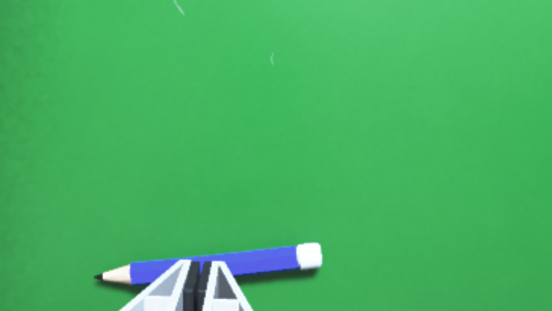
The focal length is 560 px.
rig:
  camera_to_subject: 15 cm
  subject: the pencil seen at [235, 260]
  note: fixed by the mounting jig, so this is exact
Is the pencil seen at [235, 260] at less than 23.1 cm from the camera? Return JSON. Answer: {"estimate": true}
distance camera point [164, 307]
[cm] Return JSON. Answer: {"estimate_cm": 8.6}
